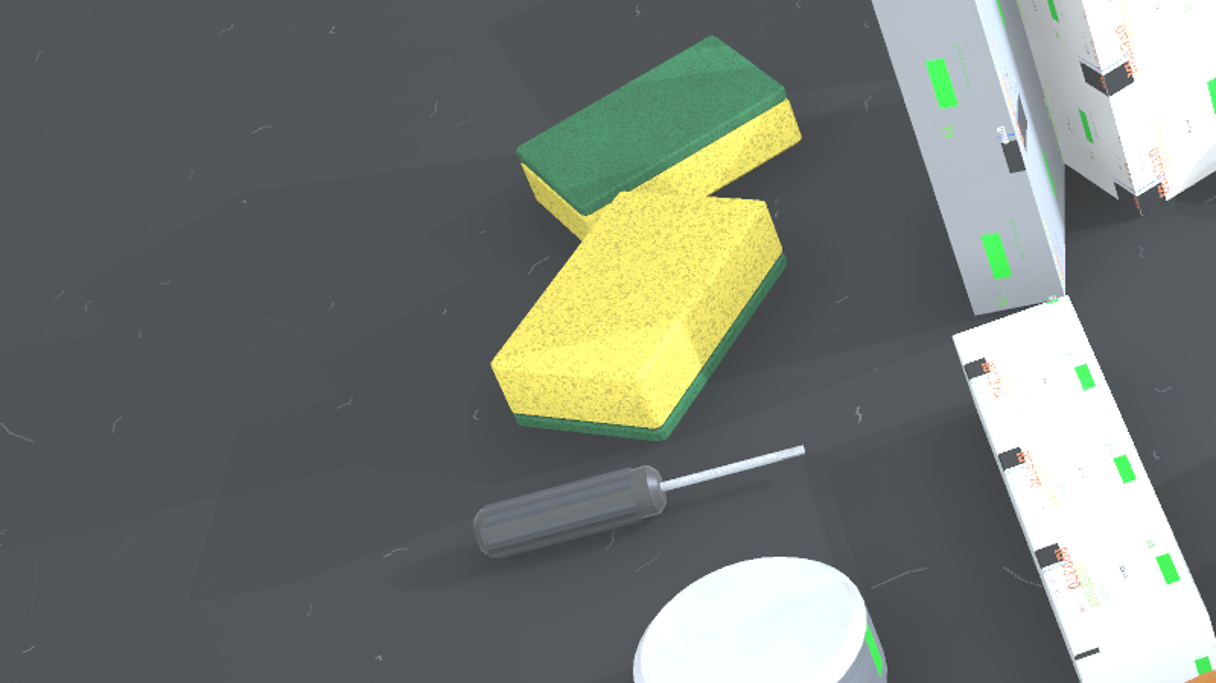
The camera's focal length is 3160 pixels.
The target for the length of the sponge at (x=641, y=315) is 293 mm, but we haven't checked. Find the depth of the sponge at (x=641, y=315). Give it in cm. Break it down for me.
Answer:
Real span: about 12.2 cm
Edges: (556, 430), (731, 197)
Apparent span = sqrt((731 - 556)^2 + (430 - 197)^2) = 291 px
Depth = focal length * real span / apparent span = 3160 * 12.2 / 291 = 132.5 cm
